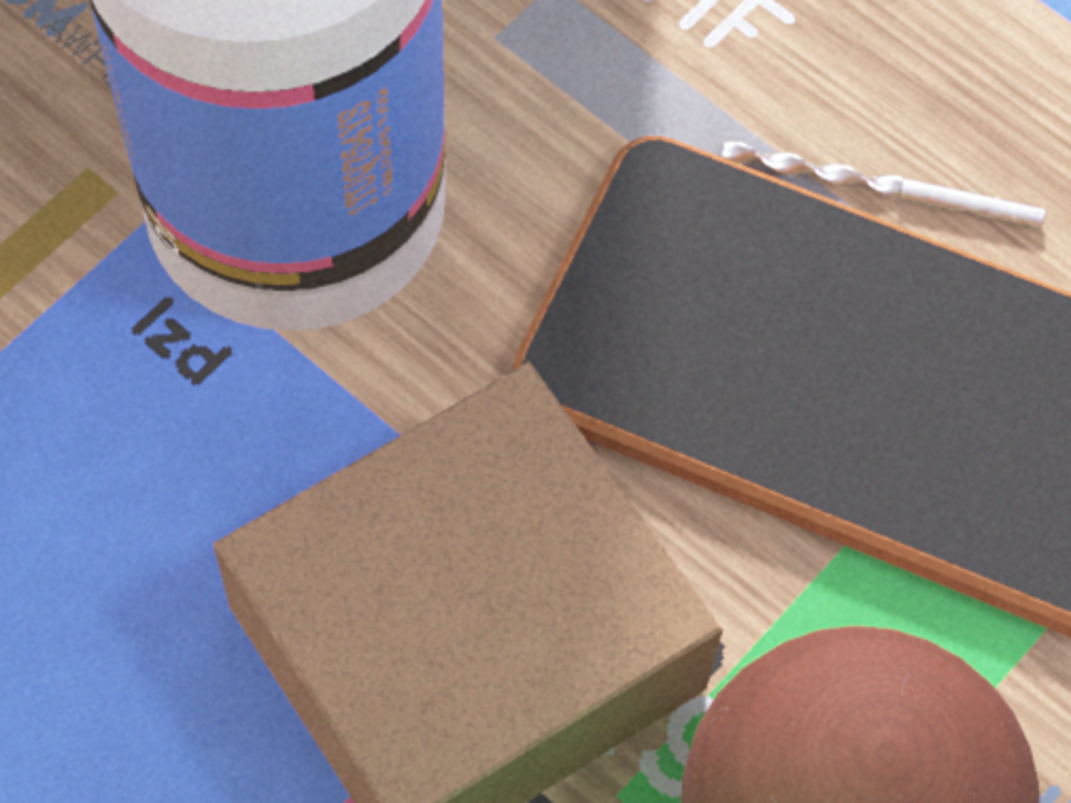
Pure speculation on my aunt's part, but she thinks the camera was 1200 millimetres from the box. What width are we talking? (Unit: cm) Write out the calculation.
Depth ≈ 43.7 cm
Edges: (299, 716), (633, 508)
Span in the image = √((633 − 299)² + (716 − 508)²) = 393 px
Focal length ≈ 2390 px
Actual span = depth × span in the image / focal length = 43.7 × 393 / 2390 = 7.2 cm
